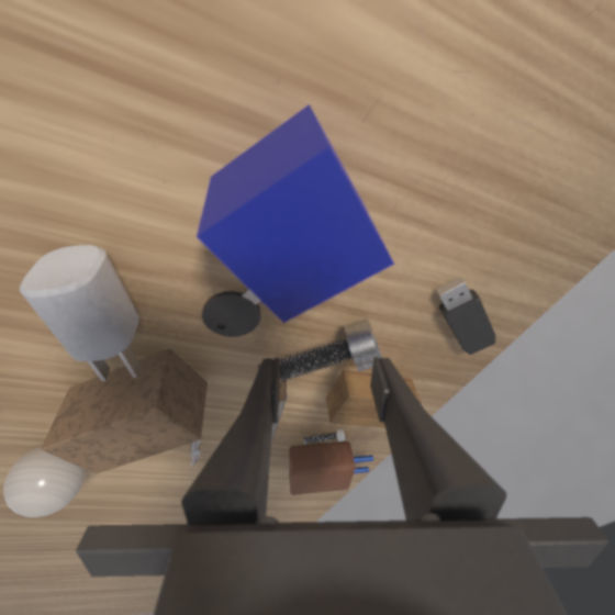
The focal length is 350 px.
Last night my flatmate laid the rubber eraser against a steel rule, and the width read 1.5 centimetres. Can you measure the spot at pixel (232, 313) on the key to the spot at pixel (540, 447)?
The distance is about 251.8 centimetres.
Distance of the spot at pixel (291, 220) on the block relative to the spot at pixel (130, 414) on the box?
About 11.3 centimetres apart.
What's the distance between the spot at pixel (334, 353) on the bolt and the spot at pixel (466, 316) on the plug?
They're about 6.4 centimetres apart.
